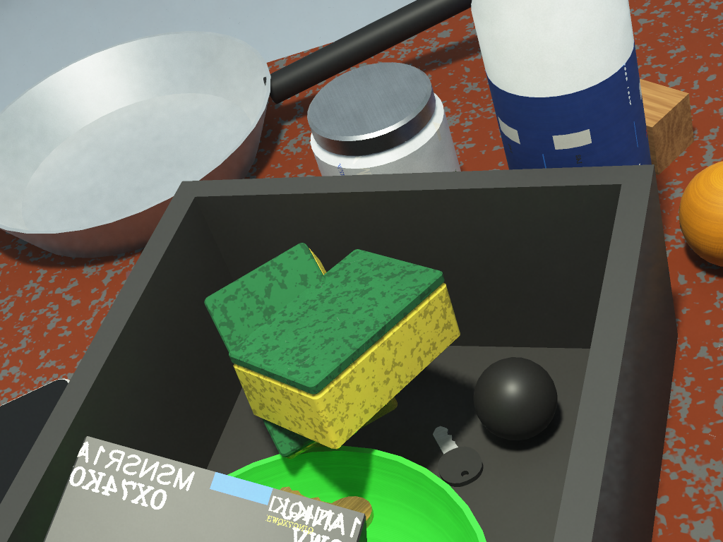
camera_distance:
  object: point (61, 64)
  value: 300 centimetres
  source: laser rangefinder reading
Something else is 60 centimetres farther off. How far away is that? Going by the figure you gave, it's 360 centimetres.
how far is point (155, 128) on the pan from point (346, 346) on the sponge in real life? It comes to 52.3 centimetres.
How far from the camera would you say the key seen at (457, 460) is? Depth: 71.9 centimetres.
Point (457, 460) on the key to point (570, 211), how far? 16.1 centimetres
